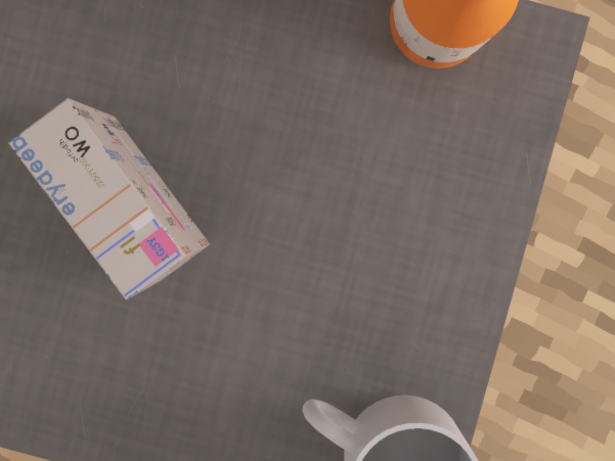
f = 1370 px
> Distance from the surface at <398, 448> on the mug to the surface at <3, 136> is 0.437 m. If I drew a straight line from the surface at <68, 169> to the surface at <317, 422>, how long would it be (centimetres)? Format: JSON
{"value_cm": 28.7}
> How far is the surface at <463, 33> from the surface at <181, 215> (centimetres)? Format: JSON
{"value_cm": 29.5}
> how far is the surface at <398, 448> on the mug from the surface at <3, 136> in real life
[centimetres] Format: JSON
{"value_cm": 43.7}
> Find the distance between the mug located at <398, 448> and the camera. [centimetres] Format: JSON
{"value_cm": 119.3}
